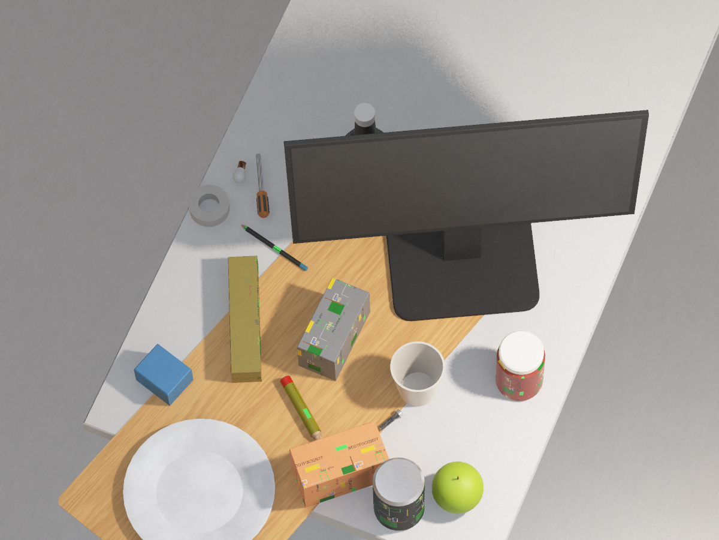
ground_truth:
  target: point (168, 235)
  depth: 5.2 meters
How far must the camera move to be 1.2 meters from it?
4 meters.
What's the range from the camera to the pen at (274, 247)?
4.44 meters.
